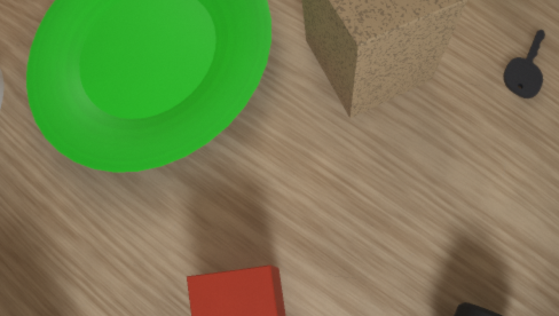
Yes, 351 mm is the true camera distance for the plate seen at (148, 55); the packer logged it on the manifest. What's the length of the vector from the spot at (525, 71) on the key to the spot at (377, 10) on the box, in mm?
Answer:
Roughly 159 mm
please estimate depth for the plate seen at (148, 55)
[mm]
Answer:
351 mm
